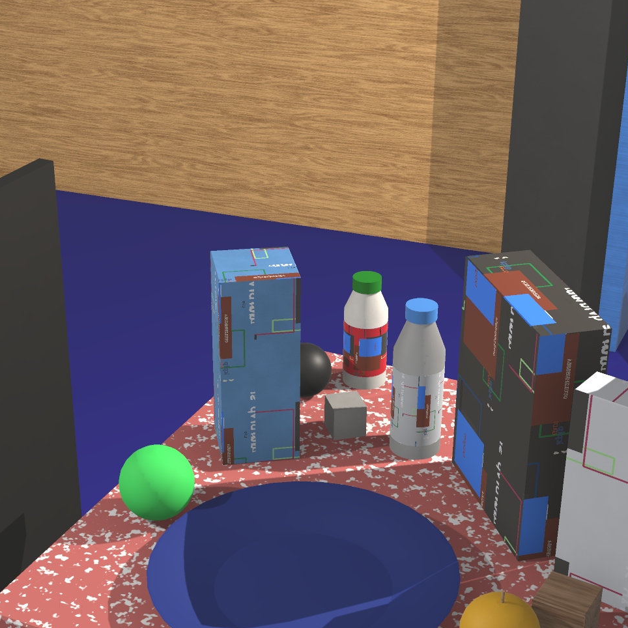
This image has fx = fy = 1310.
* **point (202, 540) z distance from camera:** 111.9cm
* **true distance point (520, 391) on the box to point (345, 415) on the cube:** 25.6cm
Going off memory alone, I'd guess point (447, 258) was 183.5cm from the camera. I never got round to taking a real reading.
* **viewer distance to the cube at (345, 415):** 128.4cm
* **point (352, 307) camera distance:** 135.6cm
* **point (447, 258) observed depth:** 363.3cm
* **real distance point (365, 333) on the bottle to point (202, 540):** 33cm
